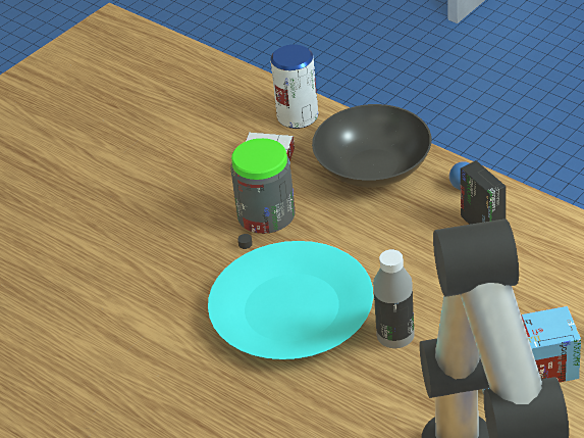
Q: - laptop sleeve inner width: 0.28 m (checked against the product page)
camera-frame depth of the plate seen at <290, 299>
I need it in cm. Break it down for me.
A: Actual size ≈ 22.6 cm
Edges: (208, 300), (372, 300)
Size in the image = 372 − 208 = 164 px
Focal length ≈ 1540 px
Depth = focal length × actual size / size in the image = 1540 × 22.6 / 164 = 212.2 cm
